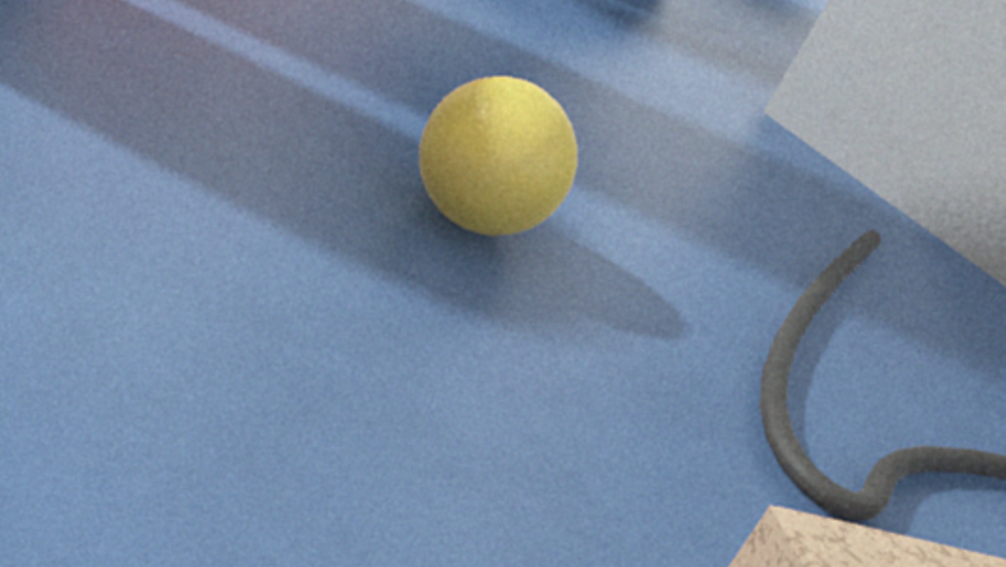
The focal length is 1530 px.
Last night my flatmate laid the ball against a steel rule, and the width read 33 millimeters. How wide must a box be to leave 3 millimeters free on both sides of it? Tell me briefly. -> That comes to 39 millimeters.
